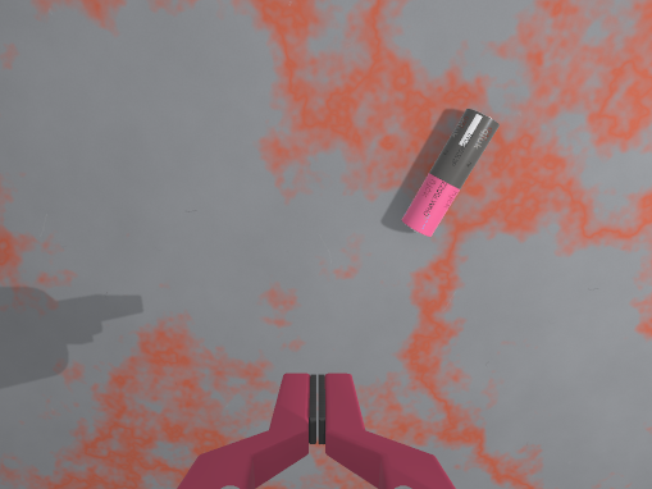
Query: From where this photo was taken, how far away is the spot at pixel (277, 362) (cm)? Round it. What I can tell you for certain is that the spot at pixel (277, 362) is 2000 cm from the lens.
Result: That 2000 cm doesn't fit this picture. I'd estimate 27 cm.
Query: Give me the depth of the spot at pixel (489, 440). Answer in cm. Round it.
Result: 29 cm.
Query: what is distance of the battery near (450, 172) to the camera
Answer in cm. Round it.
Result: 21 cm.
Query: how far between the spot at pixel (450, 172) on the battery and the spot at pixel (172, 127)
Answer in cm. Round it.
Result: 15 cm.
